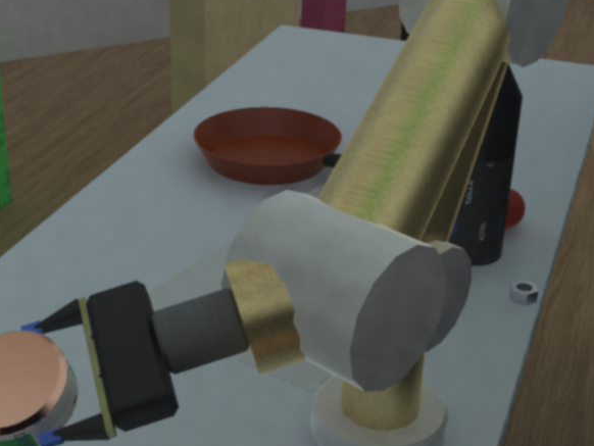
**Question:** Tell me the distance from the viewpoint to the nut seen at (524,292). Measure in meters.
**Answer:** 1.43 metres

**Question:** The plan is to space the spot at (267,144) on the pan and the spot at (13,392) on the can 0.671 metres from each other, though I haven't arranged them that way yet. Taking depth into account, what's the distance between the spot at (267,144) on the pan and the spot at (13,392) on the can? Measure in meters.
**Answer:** 1.14 metres

